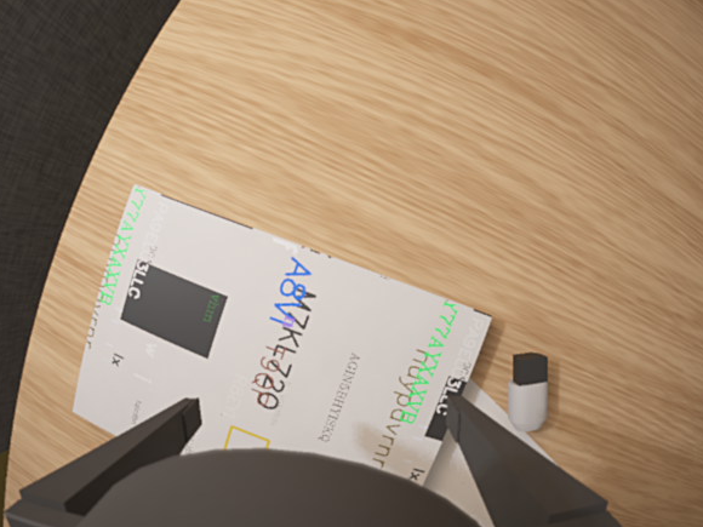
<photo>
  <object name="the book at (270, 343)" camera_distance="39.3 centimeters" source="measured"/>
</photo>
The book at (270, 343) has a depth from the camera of 39.3 centimeters.
